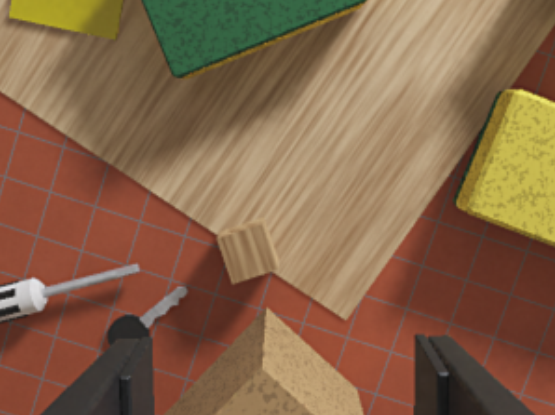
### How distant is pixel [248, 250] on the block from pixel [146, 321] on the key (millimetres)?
66mm

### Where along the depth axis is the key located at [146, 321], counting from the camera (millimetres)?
381mm

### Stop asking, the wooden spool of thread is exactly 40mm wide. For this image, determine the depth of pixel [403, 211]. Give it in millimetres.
376mm

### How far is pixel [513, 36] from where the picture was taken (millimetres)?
365mm

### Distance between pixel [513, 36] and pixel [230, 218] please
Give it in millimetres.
156mm

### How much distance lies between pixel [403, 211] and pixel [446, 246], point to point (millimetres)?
27mm

